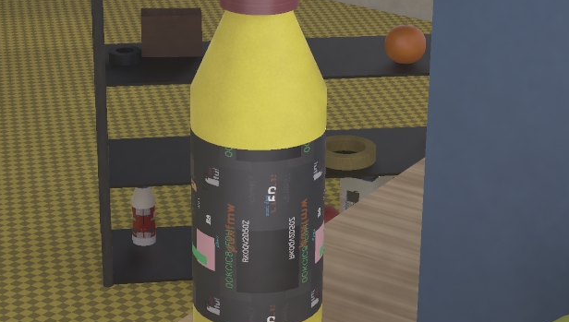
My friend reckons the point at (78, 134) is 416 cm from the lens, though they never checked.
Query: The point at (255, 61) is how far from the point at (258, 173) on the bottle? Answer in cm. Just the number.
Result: 4.3
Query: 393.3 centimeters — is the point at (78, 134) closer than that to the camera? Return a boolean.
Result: True
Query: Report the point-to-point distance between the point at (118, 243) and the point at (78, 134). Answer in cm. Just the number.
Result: 59.8
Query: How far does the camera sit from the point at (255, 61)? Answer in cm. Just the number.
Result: 52.9
